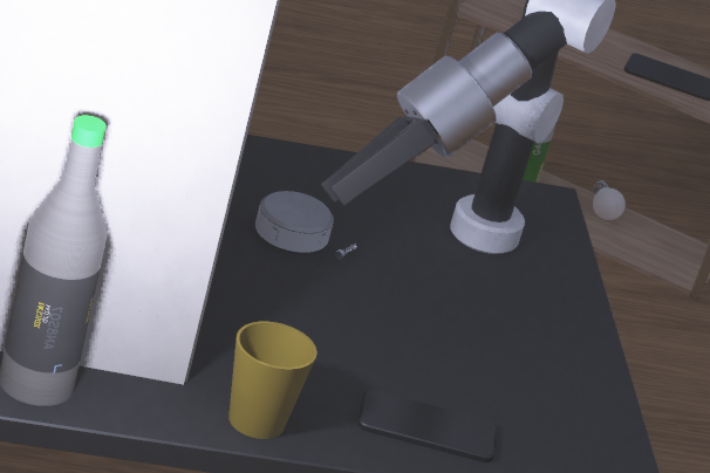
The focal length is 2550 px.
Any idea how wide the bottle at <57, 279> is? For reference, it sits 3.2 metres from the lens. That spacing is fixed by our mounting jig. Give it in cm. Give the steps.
Distance = 320.0 cm, as given
Opposite edges: (24, 252), (100, 268)
Size in pixels = √((100 − 24)² + (268 − 252)²) = 78 px
Actual size = distance × size in pixels / focal length = 320.0 × 78 / 2550 = 9.8 cm
